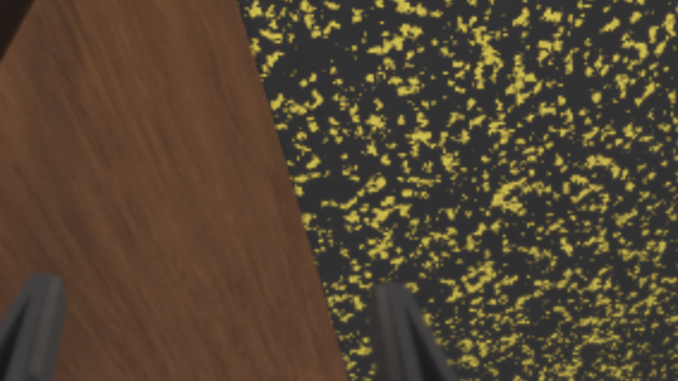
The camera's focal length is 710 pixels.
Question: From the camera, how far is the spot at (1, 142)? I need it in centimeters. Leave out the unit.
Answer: 141.5

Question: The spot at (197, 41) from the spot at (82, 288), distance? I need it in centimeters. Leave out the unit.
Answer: 80.4

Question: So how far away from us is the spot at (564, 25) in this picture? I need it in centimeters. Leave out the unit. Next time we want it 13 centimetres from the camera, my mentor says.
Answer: 36.1

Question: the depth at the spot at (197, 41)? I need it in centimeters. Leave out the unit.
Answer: 131

